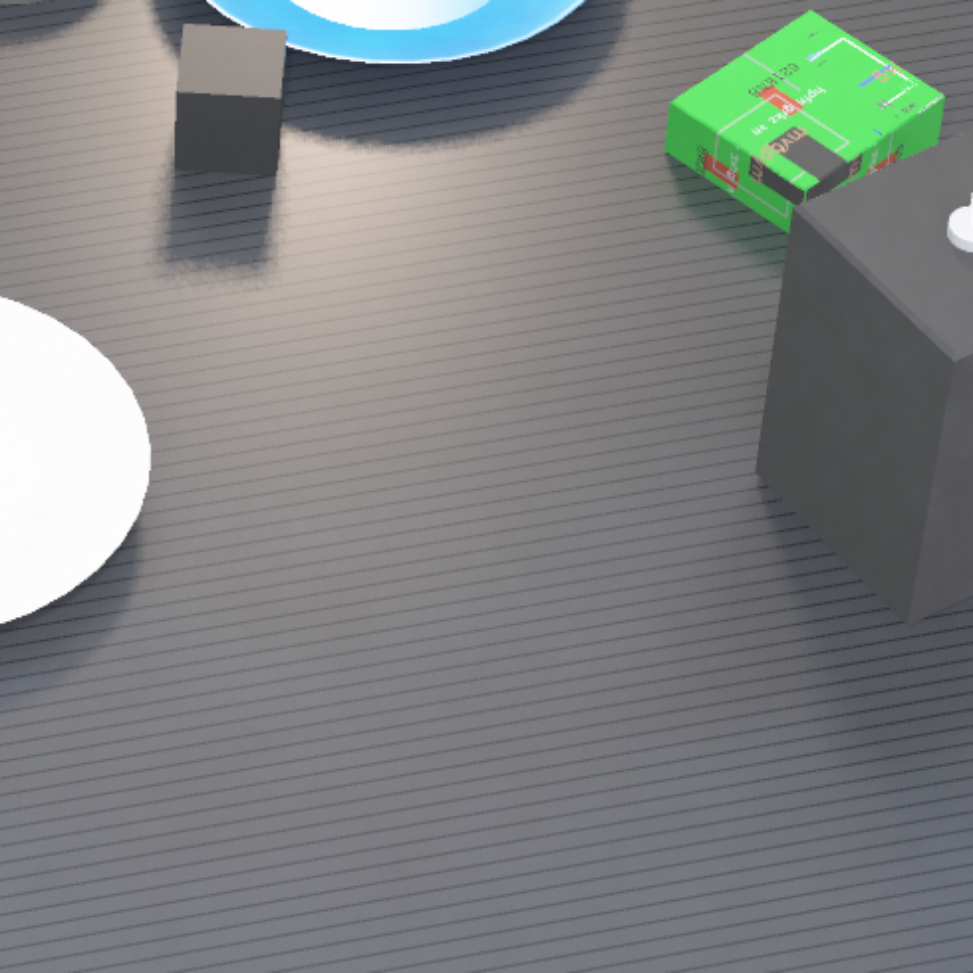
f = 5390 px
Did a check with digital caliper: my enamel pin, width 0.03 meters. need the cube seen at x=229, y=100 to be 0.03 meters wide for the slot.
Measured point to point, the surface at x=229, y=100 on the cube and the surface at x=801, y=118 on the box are 0.23 meters apart.
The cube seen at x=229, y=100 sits 2.2 meters from the camera.
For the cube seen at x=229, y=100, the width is 0.04 meters.
